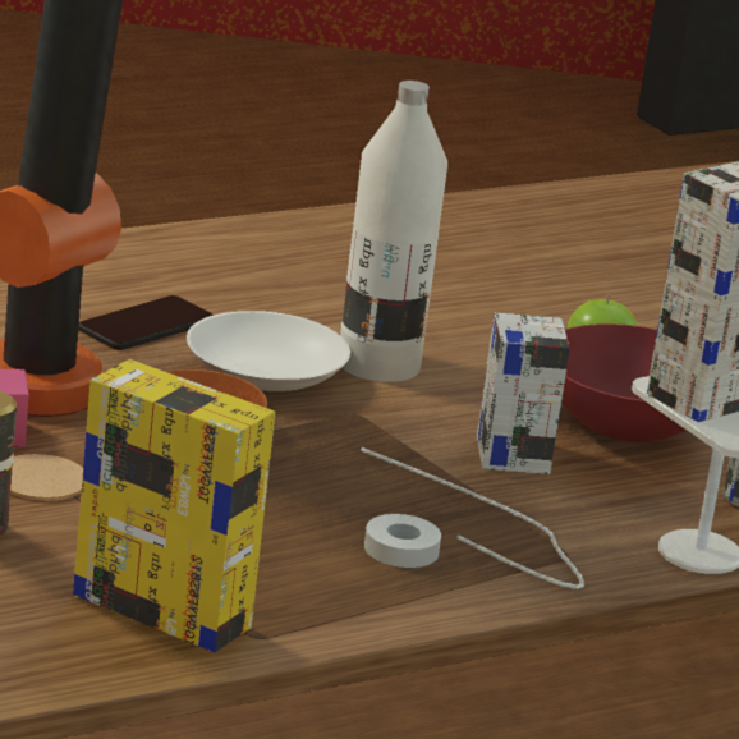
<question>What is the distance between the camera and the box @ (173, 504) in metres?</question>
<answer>2.53 m</answer>
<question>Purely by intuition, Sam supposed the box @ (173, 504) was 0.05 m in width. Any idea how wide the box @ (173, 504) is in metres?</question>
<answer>0.16 m</answer>
